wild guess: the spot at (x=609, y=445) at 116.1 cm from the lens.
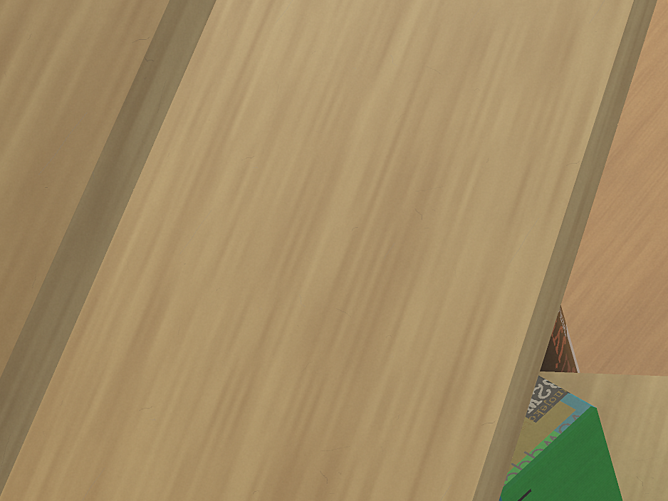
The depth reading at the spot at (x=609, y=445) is 89.1 cm.
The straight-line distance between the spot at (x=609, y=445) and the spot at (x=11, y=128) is 39 cm.
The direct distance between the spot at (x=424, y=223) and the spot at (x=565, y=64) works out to 5 cm.
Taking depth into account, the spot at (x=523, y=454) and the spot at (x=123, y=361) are 11.6 cm apart.
